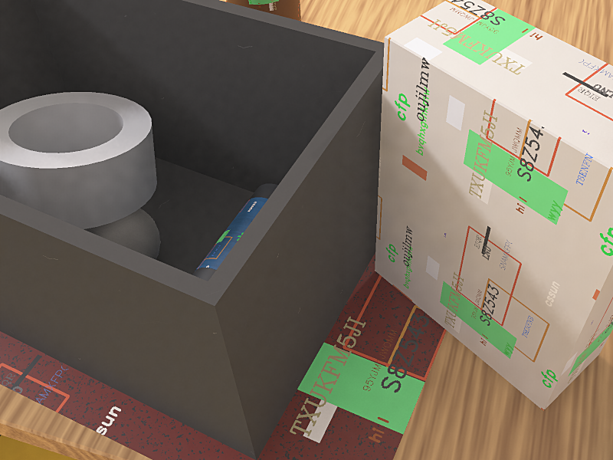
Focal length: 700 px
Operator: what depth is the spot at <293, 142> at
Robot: Looks like 20 in.
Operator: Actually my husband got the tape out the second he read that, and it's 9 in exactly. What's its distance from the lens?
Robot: That's 9 in.
